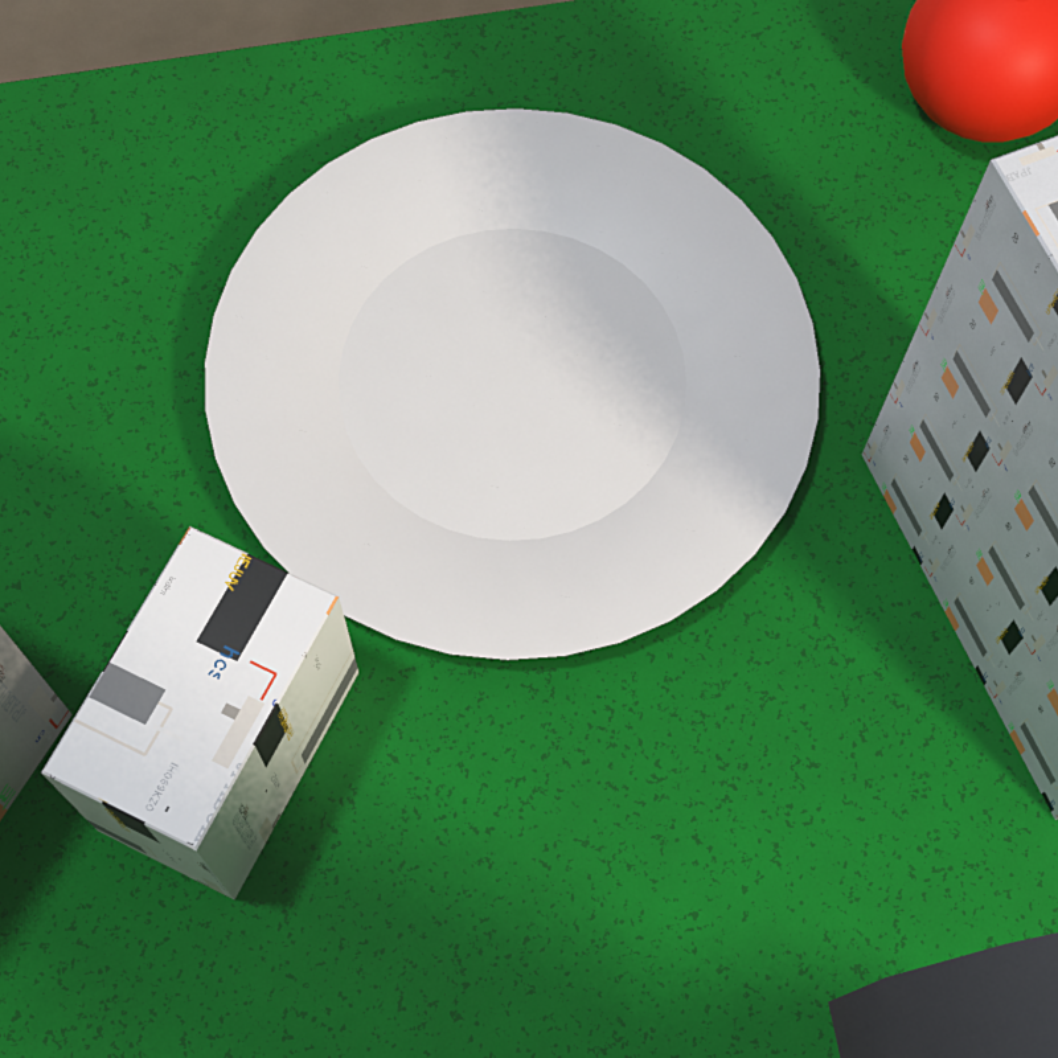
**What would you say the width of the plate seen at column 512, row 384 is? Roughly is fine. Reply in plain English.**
Width-wise, the plate seen at column 512, row 384 comes in at 23 centimetres.

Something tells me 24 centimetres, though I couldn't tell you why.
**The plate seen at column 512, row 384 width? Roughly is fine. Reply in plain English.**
In reality, the plate seen at column 512, row 384 is 23 centimetres wide.

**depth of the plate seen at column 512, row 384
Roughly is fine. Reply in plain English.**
The distance from the camera to the plate seen at column 512, row 384 is 69 centimetres.

